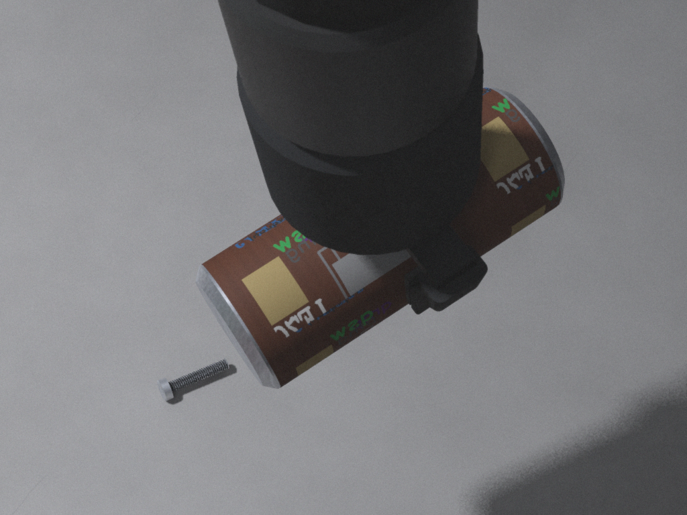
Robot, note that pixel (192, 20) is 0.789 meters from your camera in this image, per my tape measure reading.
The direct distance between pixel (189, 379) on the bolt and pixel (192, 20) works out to 0.262 meters.
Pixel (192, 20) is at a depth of 0.789 meters.
